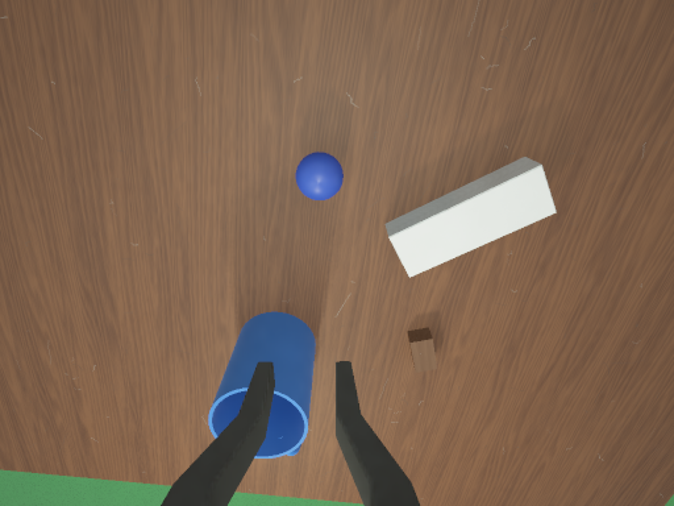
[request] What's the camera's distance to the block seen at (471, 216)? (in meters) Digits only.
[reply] 0.324
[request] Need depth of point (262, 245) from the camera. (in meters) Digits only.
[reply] 0.373
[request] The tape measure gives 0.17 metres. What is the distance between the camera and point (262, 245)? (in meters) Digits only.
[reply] 0.17
